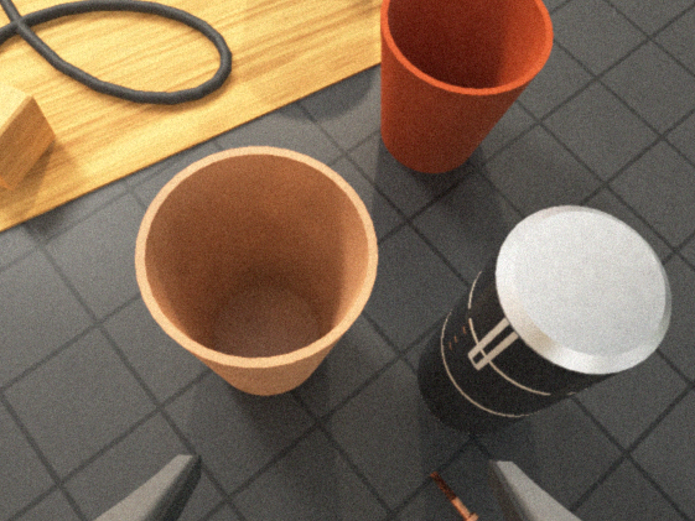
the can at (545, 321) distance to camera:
18.5 cm
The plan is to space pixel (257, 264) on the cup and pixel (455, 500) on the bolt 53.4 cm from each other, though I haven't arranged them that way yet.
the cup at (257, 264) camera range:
29.9 cm
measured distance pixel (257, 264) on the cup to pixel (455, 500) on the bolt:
13.7 cm
